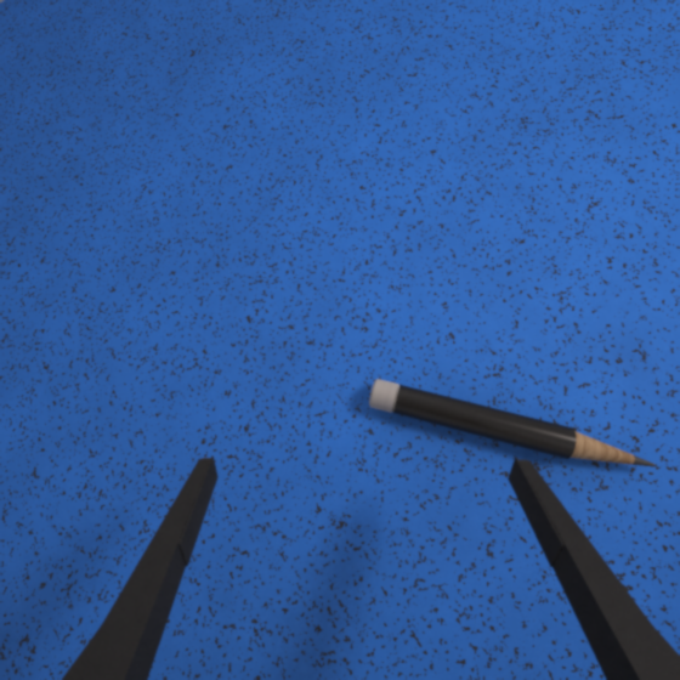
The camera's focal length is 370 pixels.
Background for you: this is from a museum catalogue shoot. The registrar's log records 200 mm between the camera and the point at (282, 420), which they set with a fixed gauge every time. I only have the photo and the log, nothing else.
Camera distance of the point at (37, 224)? 267 mm
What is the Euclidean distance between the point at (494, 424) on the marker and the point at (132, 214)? 265 mm
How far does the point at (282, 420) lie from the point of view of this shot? 200 mm
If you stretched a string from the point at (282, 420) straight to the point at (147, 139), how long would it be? 239 mm
